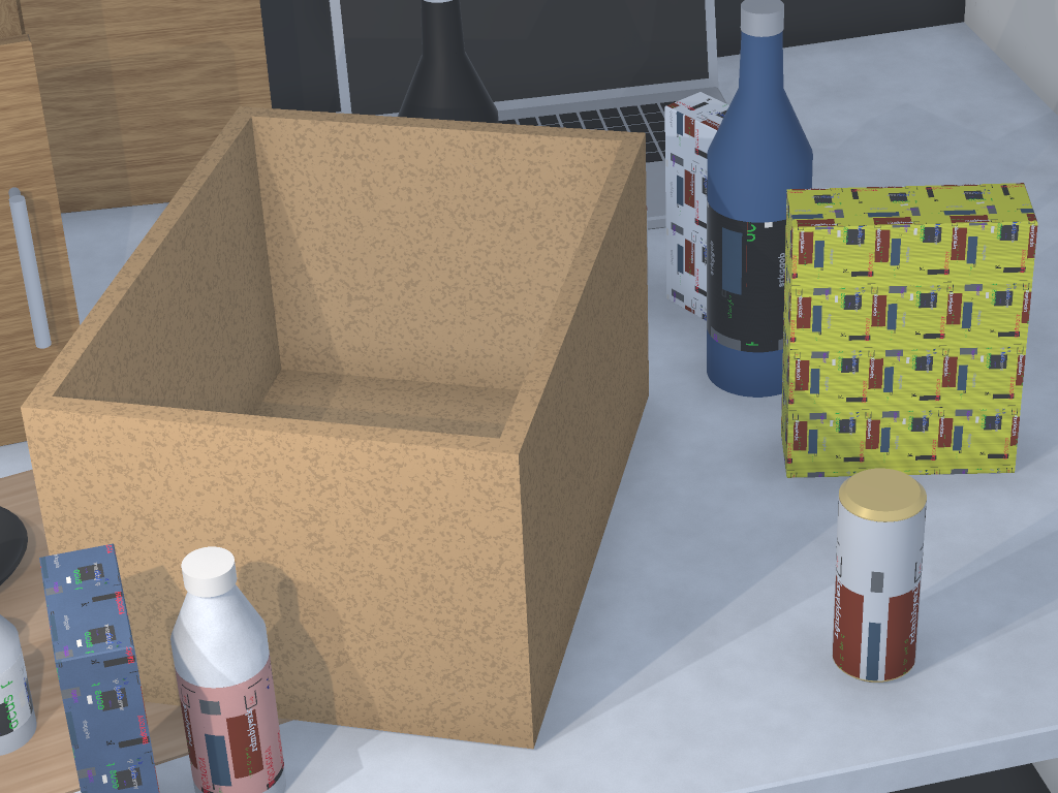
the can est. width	0.05 metres.
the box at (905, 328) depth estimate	1.57 metres.
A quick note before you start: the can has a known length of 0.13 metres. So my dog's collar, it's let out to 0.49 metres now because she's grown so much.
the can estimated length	0.13 metres.
